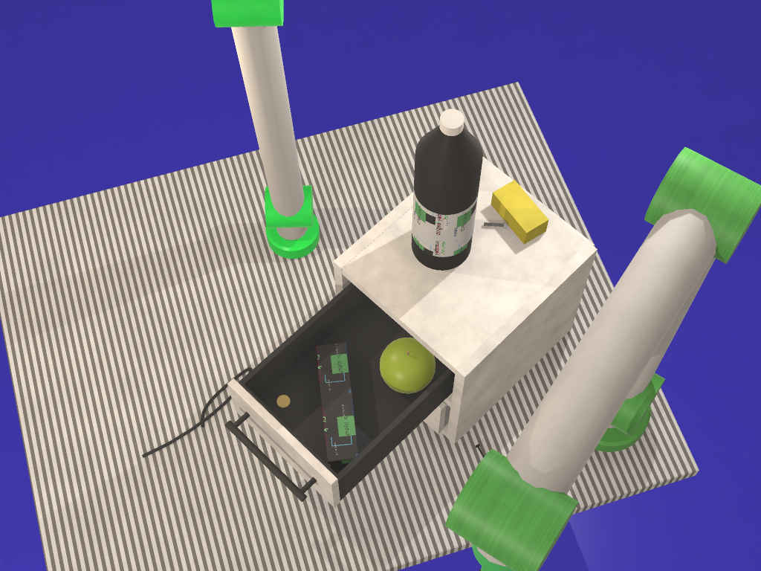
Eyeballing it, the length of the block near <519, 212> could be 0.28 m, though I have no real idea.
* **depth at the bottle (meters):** 1.51
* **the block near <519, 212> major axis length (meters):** 0.09
